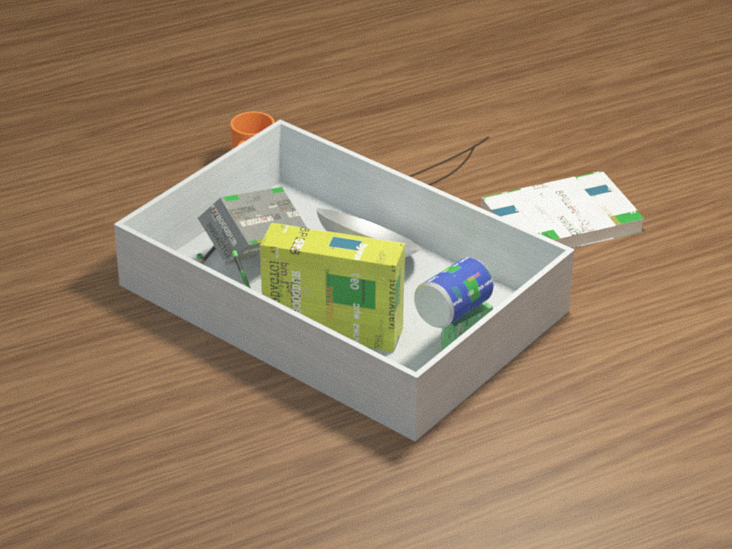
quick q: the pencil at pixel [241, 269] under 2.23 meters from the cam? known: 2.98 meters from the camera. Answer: no
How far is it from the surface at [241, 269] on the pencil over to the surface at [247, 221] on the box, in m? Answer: 0.08 meters
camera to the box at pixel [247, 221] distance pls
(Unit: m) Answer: 3.02 meters
